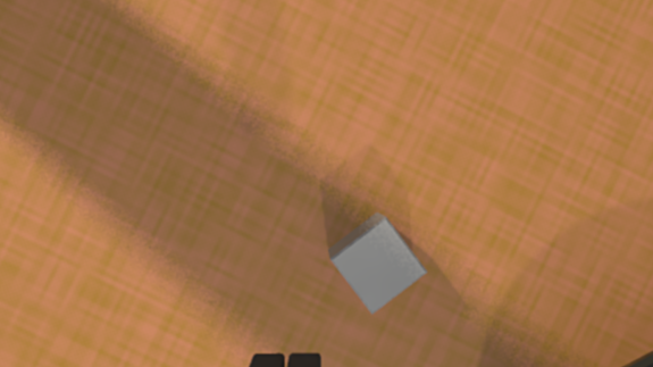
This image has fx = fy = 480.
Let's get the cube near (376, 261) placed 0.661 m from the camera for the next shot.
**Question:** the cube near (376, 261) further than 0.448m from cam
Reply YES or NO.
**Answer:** NO

